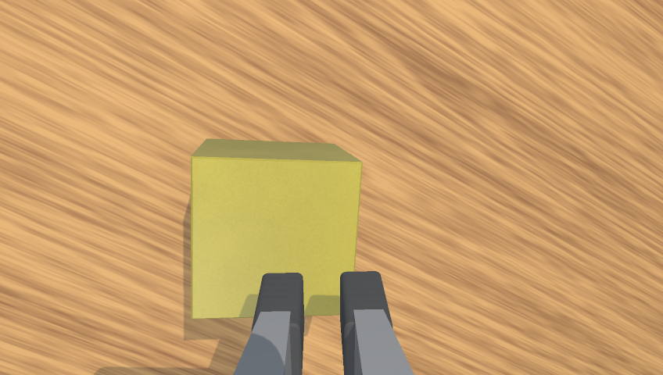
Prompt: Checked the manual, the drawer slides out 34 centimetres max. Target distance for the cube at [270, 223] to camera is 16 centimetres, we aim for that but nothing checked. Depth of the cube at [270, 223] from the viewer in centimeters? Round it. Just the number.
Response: 14

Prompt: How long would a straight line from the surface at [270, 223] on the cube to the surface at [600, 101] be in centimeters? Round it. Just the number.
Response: 16

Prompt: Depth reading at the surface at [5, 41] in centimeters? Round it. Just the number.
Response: 17

